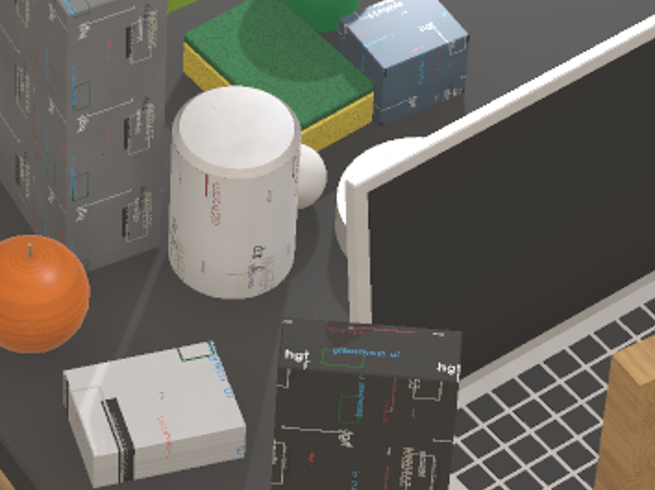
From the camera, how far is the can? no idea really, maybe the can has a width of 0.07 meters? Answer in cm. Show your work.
Actual size ≈ 7.2 cm
Opposite edges: (171, 189), (297, 196)
Apparent size = √((297 - 171)² + (196 - 189)²) = 126 px
Focal length ≈ 4810 px
Distance from the camera = focal length · actual size / apparent size = 4810 · 7.2 / 126 = 274.9 cm
